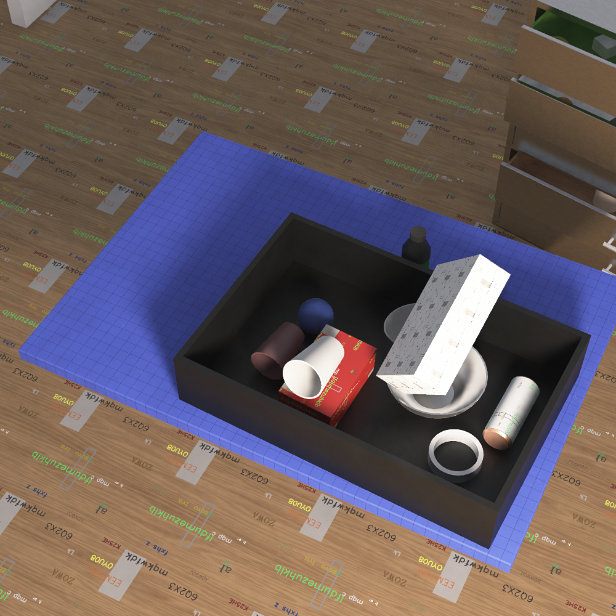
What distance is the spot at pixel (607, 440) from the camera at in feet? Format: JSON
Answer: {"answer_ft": 9.5}
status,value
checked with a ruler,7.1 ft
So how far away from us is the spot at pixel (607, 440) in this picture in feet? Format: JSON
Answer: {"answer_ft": 7.1}
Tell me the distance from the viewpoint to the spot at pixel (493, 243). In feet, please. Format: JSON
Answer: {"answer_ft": 5.7}
